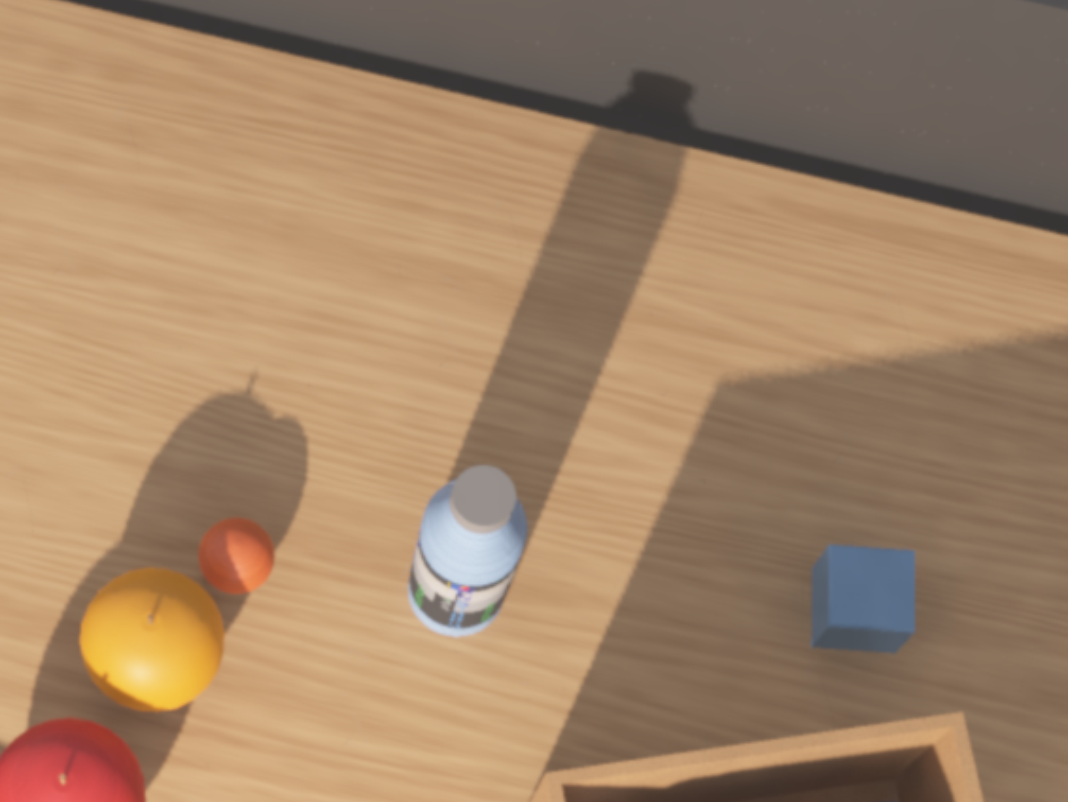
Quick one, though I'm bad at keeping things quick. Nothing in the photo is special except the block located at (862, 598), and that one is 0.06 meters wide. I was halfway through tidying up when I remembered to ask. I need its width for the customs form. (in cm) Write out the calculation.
True span = 6.0 cm (your figure)
So the width is 6.0 cm.
